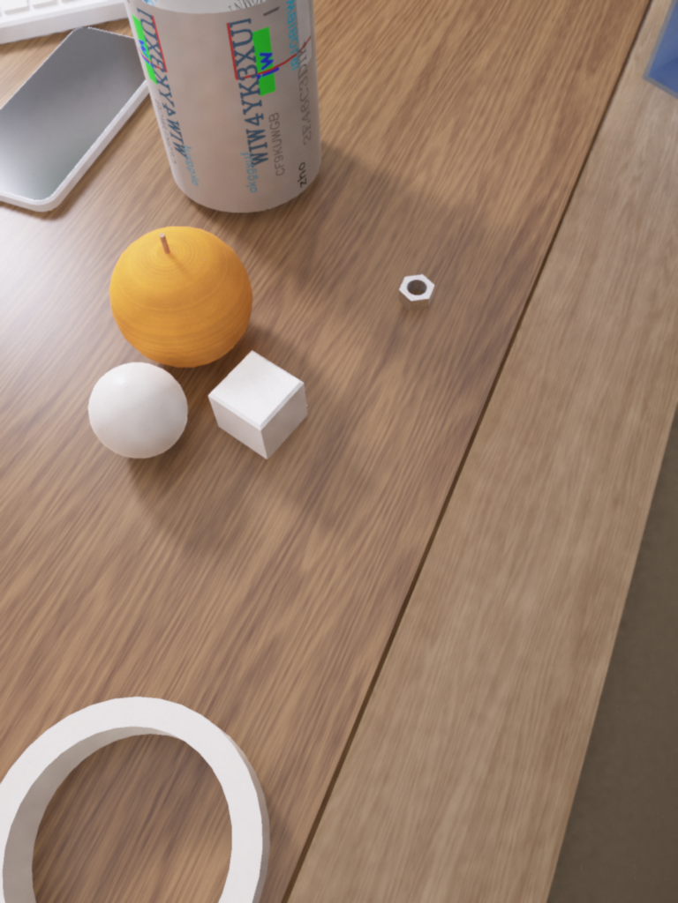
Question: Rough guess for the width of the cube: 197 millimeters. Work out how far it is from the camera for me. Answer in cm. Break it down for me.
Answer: Actual size ≈ 3.9 cm
Endpoints: (228, 375), (292, 432)
Apparent size = √((292 - 228)² + (432 - 375)²) = 86 px
Focal length ≈ 710 px
Depth = focal length × actual size / apparent size = 710 × 3.9 / 86 = 32.2 cm
